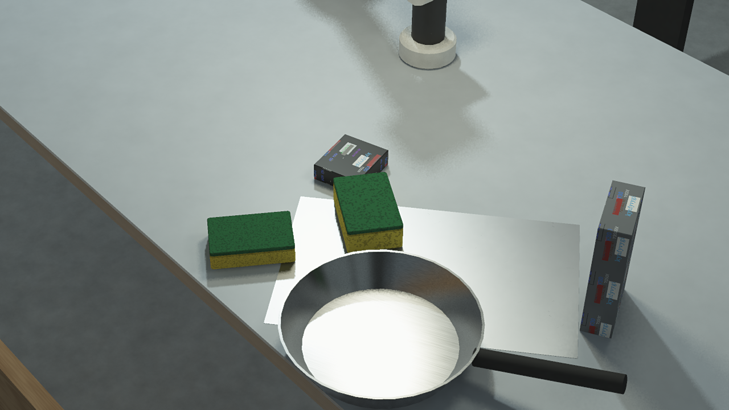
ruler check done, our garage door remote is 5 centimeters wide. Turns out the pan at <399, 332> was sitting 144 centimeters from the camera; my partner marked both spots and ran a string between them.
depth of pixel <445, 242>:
157 centimeters
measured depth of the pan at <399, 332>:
144 centimeters
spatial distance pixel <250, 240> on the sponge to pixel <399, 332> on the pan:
23 centimeters
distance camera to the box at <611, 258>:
136 centimeters
